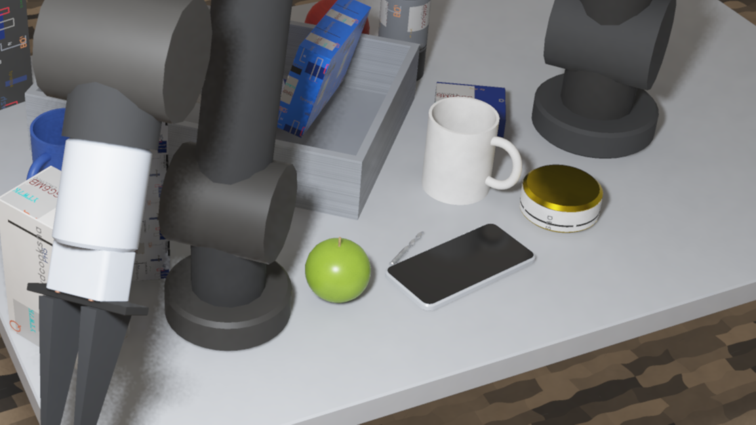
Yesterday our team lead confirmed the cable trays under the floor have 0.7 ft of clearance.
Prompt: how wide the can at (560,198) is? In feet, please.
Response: 0.3 ft

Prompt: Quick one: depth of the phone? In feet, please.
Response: 4.7 ft

